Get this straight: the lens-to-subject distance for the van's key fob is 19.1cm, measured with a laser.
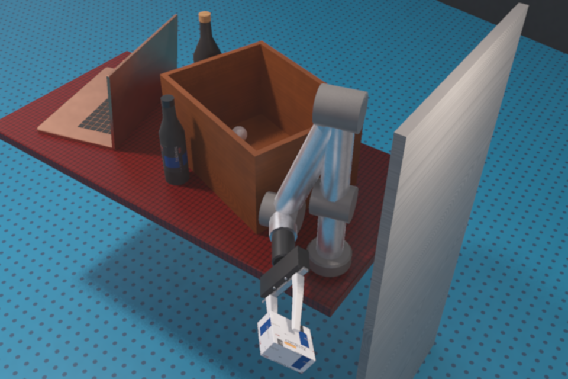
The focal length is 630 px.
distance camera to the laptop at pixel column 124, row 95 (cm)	158.5
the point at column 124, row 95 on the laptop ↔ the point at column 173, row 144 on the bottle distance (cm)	23.9
